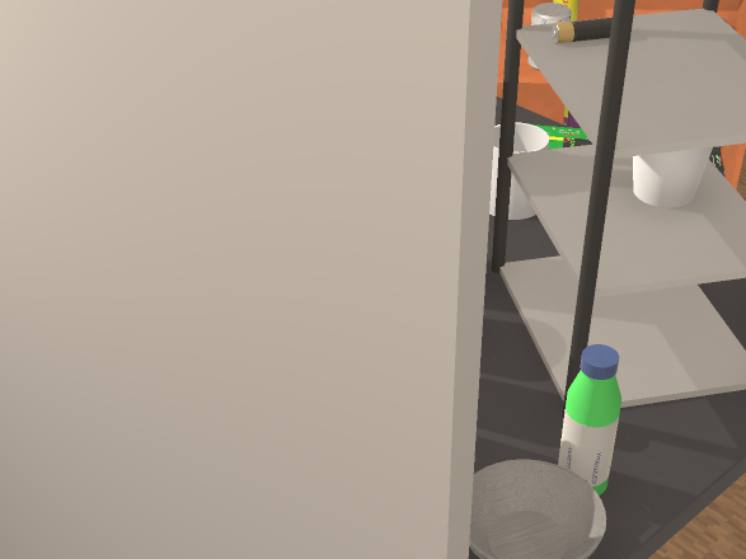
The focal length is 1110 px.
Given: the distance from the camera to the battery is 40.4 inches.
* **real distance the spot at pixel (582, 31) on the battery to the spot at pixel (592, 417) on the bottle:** 14.6 inches
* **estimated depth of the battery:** 40.4 inches
